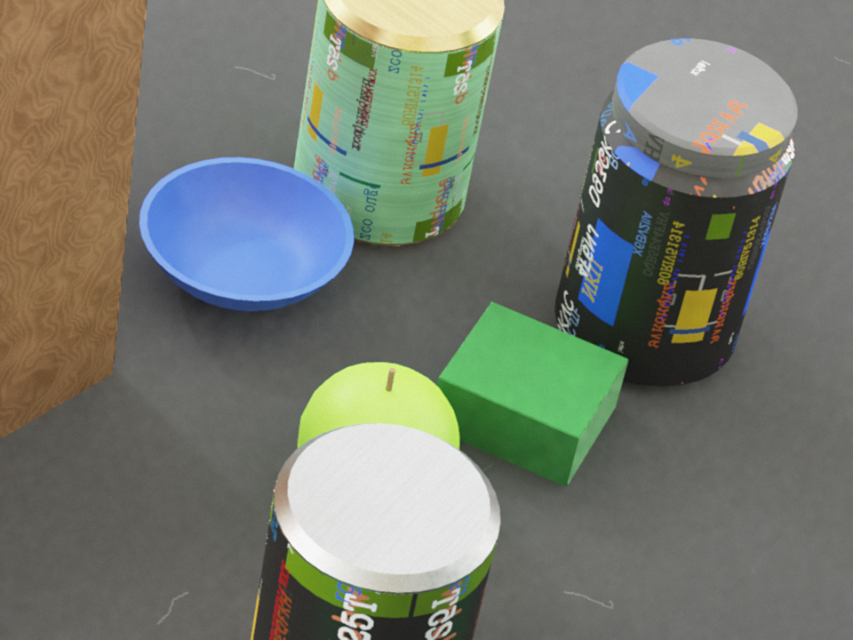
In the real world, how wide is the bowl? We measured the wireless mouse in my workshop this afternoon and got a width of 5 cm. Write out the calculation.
Distance from the camera ≈ 108.3 cm
Opposite edges: (141, 234), (353, 234)
Size in the image = 353 - 141 = 212 px
Focal length ≈ 2700 px
Actual size = distance from the camera · size in the image / focal length = 108.3 · 212 / 2700 = 8.5 cm
